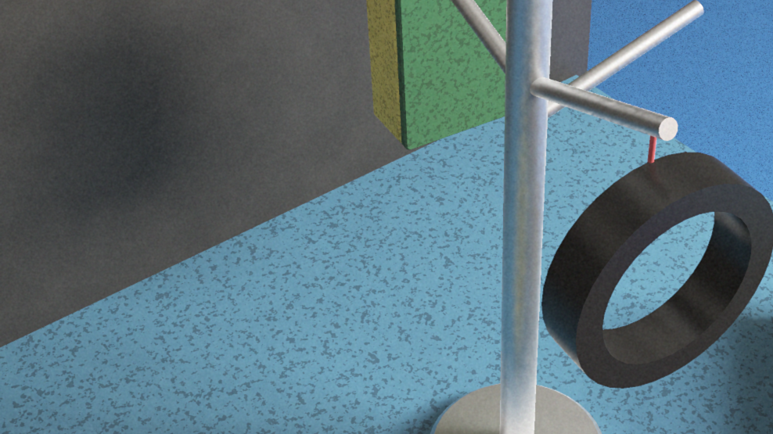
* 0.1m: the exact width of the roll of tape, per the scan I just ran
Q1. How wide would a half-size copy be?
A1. 0.05m

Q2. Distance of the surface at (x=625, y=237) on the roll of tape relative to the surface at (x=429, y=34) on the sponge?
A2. about 0.23m

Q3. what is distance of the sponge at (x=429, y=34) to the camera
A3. about 0.68m

